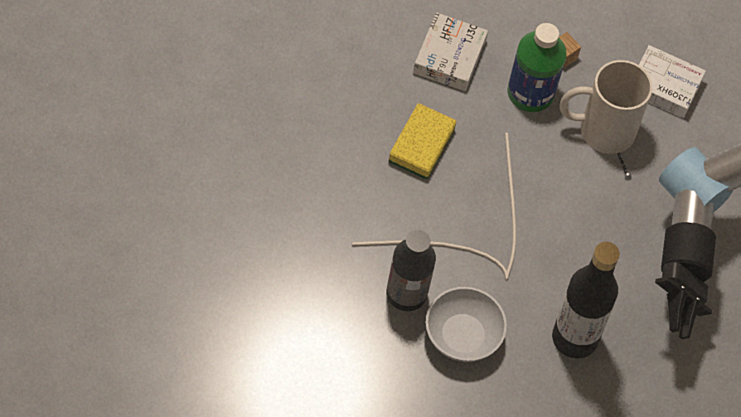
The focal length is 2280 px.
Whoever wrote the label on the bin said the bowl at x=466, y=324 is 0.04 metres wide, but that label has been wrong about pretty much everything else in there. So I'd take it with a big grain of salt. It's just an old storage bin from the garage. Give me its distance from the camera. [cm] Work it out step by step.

True size: about 9.9 cm
Edges: (426, 324), (506, 324)
Size in pixels = 506 - 426 = 80 px
Depth = focal length * true size / size in pixels = 2280 * 9.9 / 80 = 282.1 cm
